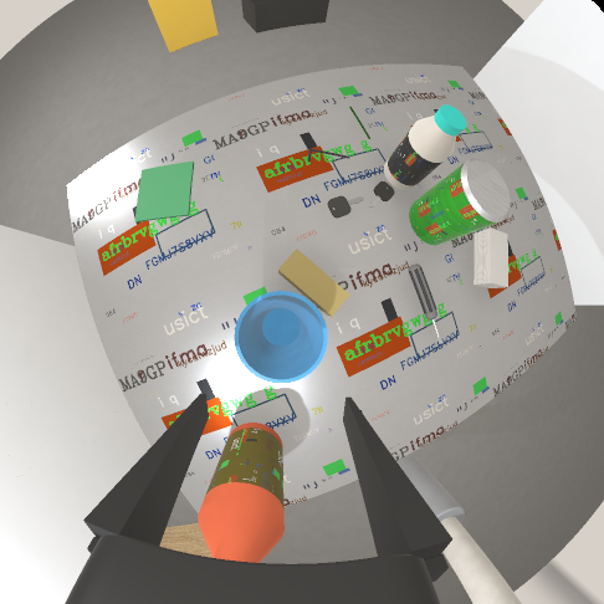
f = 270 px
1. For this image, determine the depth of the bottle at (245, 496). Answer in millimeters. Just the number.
157
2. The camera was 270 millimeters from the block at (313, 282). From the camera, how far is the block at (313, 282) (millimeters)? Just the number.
270
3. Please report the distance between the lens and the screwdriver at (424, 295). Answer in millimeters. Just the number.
296
